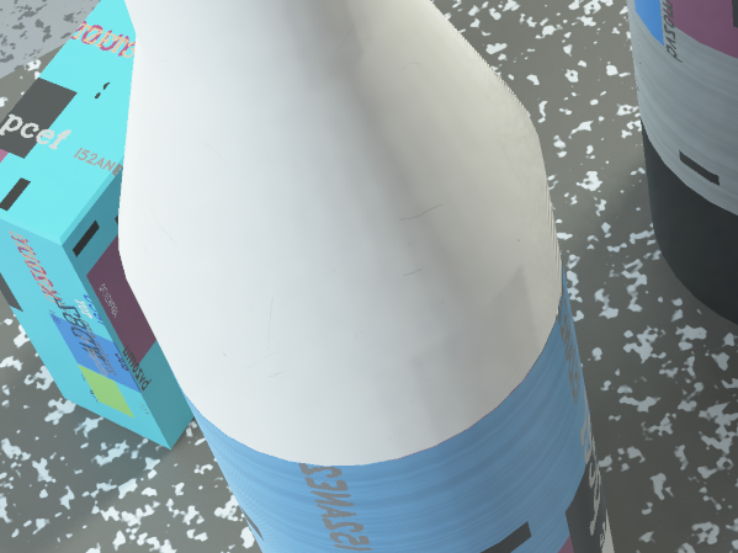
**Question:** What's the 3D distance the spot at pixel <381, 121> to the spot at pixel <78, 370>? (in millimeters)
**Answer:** 185

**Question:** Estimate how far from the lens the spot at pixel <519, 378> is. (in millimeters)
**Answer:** 270

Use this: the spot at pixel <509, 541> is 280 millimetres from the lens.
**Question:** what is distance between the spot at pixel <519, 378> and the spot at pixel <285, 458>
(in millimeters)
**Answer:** 32

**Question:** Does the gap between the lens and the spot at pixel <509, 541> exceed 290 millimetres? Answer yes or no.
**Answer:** No.

